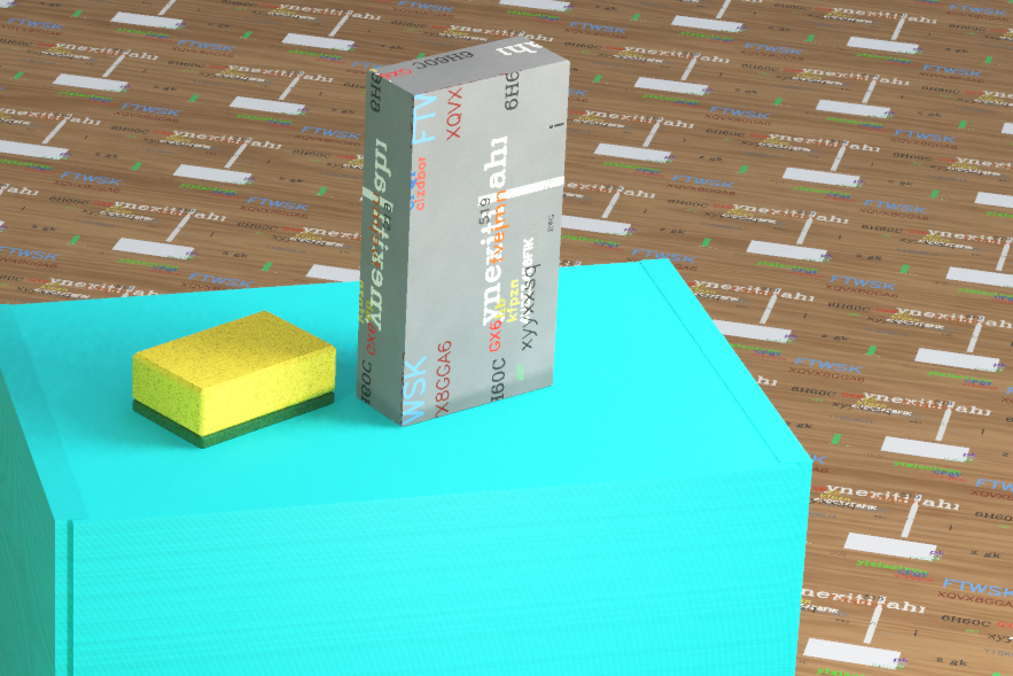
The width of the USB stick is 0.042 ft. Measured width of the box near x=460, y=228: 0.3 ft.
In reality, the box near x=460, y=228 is 0.3 ft wide.
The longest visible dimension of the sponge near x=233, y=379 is 0.3 ft.
